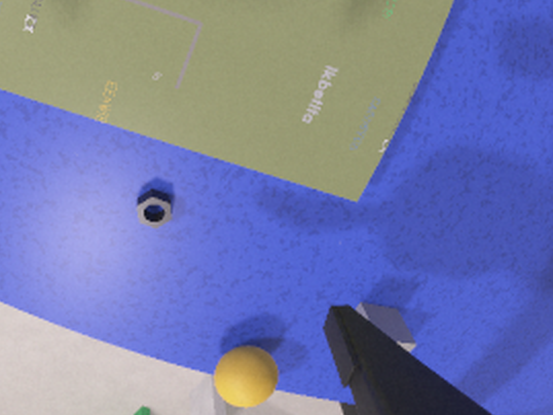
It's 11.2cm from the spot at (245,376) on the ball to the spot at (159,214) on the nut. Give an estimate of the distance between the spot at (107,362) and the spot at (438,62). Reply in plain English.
139.4cm
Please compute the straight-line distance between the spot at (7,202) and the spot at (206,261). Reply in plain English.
11cm
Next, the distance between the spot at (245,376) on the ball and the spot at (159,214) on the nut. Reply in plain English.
The stated value is 11.2cm.
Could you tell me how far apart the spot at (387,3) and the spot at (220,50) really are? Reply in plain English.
I get 7.2cm.
